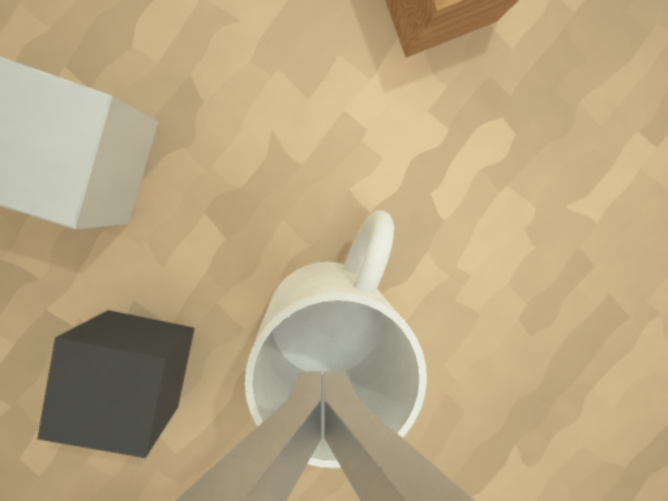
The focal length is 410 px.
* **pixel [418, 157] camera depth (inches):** 9.9
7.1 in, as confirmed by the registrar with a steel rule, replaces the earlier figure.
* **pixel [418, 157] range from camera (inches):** 7.1
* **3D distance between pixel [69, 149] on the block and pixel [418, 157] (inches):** 5.2
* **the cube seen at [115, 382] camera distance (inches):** 5.7
